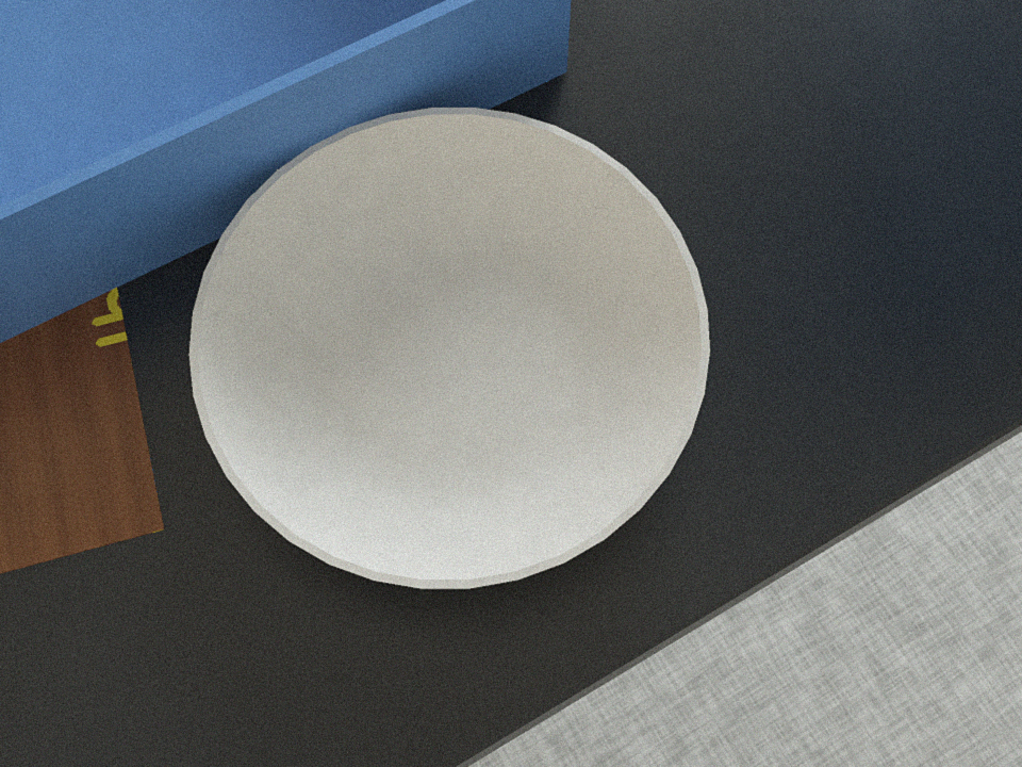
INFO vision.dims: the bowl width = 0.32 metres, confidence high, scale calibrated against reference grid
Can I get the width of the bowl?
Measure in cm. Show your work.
Actual size = 32.0 cm (your figure)
So the width is 32.0 cm.
